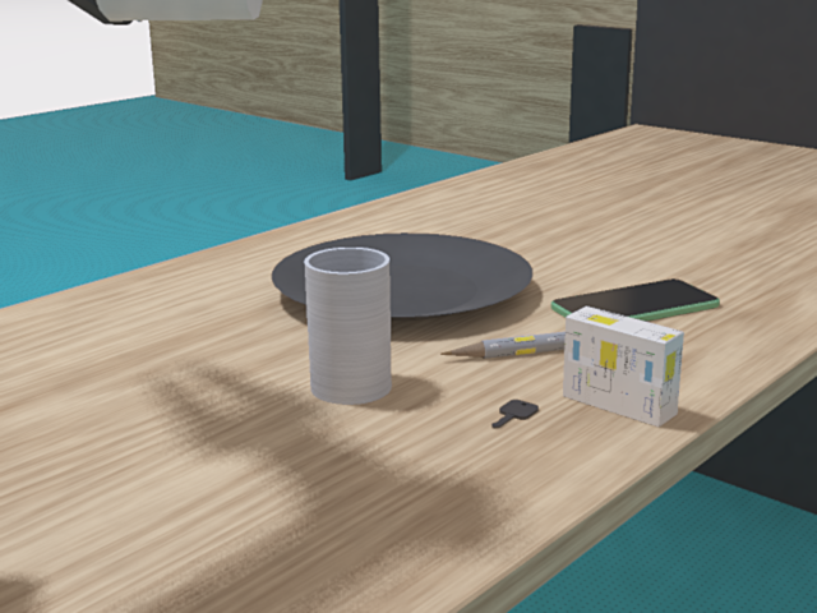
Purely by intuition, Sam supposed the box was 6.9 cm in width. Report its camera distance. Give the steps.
Real size ≈ 9.0 cm
Endpoints: (565, 352), (680, 381)
Size in the image = √((680 - 565)² + (381 - 352)²) = 119 px
Focal length ≈ 1090 px
Depth = focal length × real size / size in the image = 1090 × 9.0 / 119 = 82.4 cm
